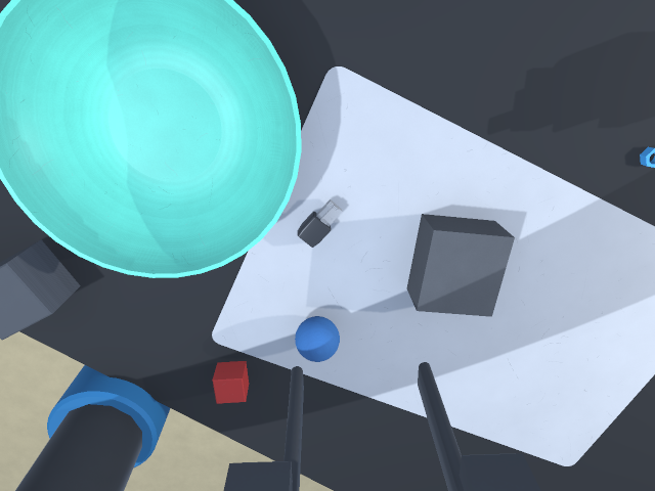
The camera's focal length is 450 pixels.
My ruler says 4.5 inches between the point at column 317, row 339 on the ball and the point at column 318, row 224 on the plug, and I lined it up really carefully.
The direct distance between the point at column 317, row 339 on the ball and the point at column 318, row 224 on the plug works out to 4.5 inches.
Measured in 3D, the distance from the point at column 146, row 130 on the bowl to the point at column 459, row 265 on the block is 12.1 inches.
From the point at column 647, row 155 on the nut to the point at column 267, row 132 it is 14 inches.
